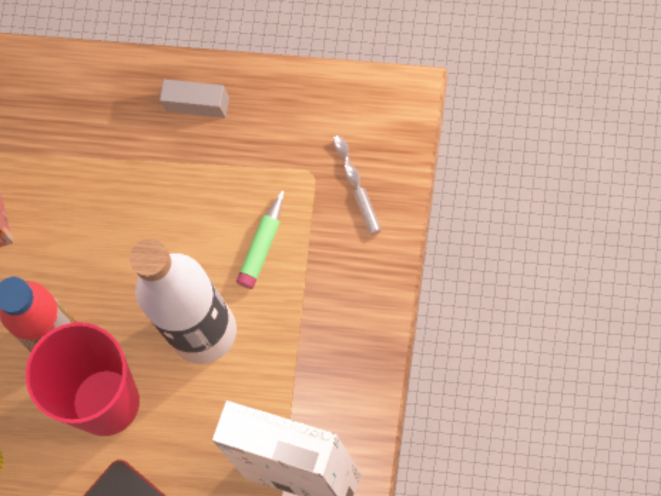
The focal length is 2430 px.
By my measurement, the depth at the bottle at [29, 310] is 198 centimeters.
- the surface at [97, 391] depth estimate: 208 centimeters
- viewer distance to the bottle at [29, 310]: 198 centimeters
